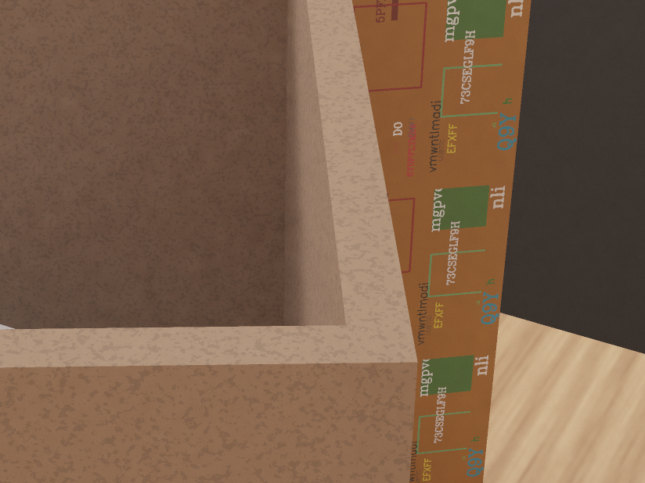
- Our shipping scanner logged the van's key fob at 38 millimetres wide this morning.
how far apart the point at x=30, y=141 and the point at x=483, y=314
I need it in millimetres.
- Around 138 millimetres
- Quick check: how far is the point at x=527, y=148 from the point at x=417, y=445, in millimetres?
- Around 483 millimetres
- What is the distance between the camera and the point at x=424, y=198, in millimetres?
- Around 422 millimetres
